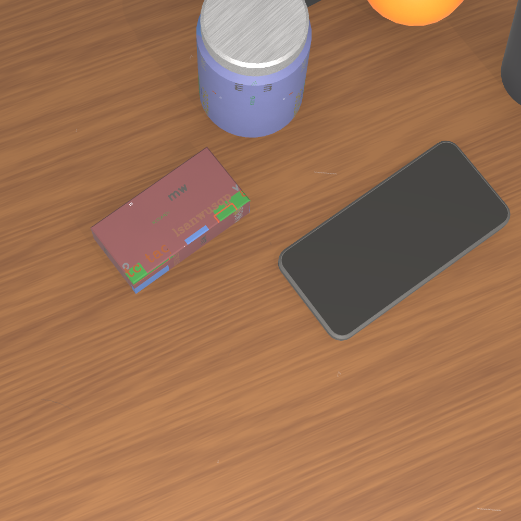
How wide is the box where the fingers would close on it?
Looks like 2in.
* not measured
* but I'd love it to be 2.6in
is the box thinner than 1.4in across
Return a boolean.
false
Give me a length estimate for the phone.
Looks like 5.8in.
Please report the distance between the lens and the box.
It's about 29.3in away.
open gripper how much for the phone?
I'd estimate 2.8in.
